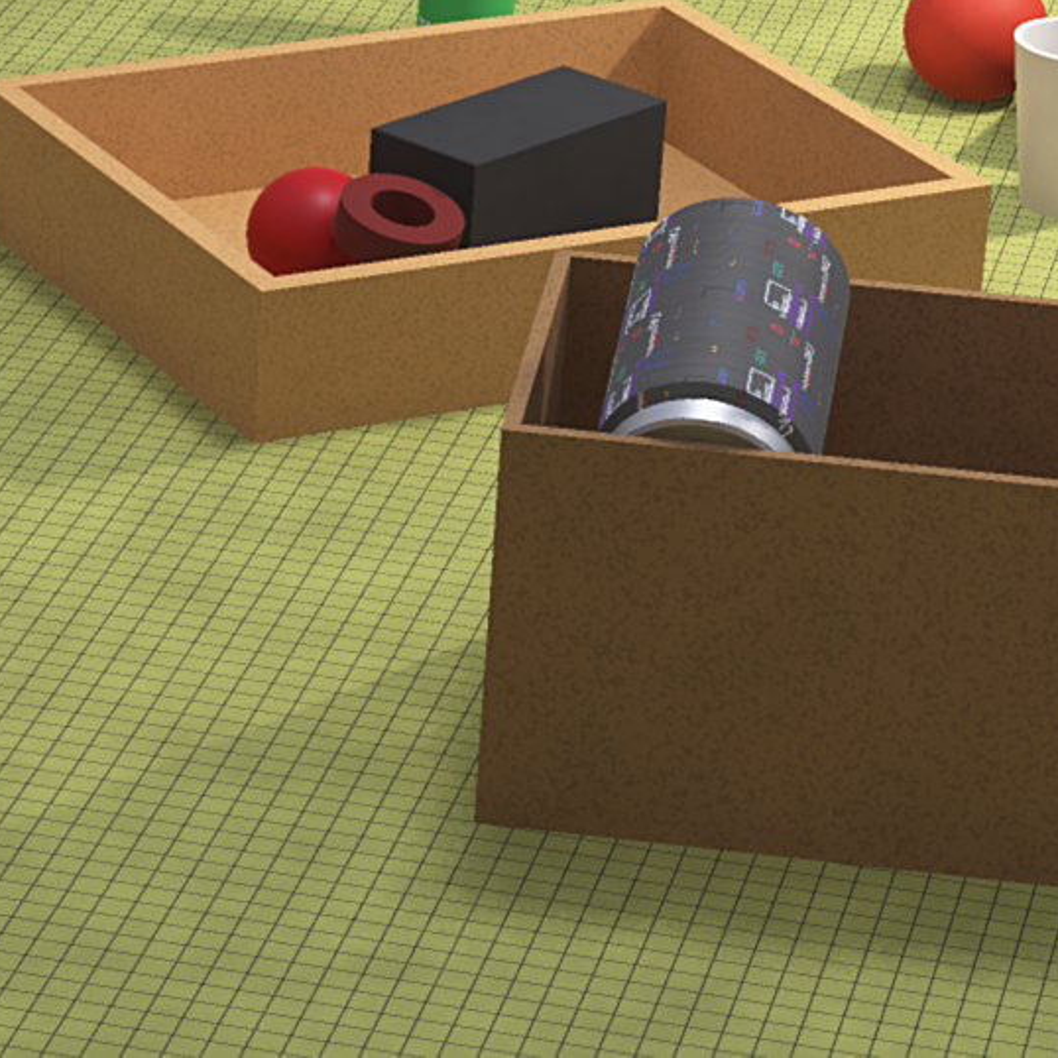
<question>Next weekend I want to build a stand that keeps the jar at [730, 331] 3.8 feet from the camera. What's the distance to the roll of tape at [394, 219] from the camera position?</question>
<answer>Looks like 9 feet.</answer>
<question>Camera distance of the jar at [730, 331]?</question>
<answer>I'd say 7.4 feet.</answer>
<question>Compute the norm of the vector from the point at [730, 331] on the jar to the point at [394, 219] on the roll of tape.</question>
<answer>About 1.7 feet.</answer>
